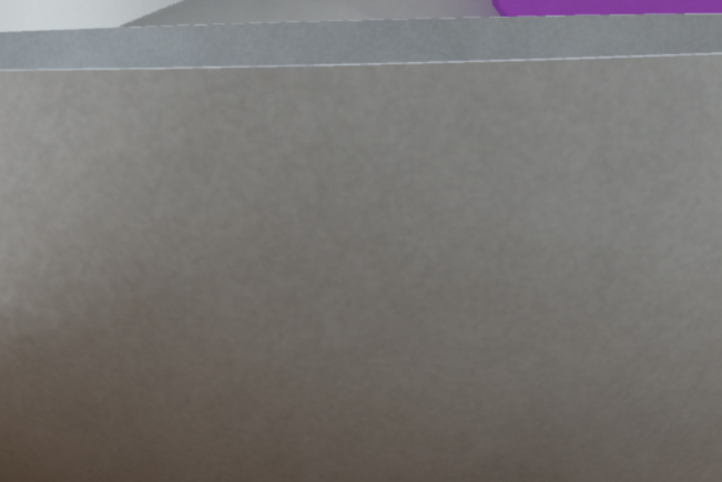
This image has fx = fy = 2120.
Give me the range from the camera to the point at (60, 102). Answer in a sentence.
The point at (60, 102) has a depth from the camera of 17.8 cm.
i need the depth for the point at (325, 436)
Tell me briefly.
The point at (325, 436) sits 19.1 cm from the camera.
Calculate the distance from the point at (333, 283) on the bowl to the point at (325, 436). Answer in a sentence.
Measured point to point, the point at (333, 283) on the bowl and the point at (325, 436) are 1.8 cm apart.
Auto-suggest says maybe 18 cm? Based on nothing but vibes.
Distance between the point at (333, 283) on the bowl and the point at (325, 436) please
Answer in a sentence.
The Euclidean distance from the point at (333, 283) on the bowl to the point at (325, 436) measures 1.8 cm.
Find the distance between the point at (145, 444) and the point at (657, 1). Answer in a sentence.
The direct distance between the point at (145, 444) and the point at (657, 1) works out to 57.8 cm.
